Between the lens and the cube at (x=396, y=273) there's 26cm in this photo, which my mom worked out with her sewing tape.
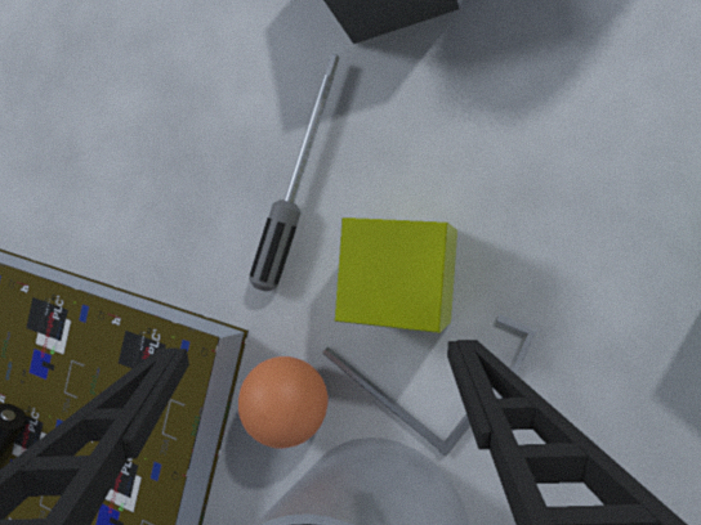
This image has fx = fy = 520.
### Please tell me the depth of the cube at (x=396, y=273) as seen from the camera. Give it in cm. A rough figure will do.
26

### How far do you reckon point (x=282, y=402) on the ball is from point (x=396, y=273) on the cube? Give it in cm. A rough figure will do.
10

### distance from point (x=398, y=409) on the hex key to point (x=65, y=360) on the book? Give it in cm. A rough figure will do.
22

